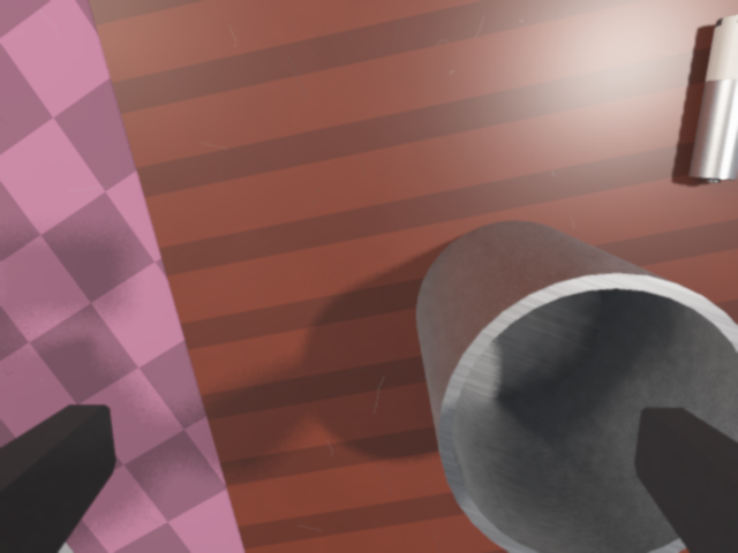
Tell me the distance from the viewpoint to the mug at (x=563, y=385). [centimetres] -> ~20.7 centimeters
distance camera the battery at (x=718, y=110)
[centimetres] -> ~17.9 centimeters
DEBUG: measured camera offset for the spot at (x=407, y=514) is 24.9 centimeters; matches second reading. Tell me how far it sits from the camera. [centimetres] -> 24.9 centimeters
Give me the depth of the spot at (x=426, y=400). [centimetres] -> ~23.7 centimeters
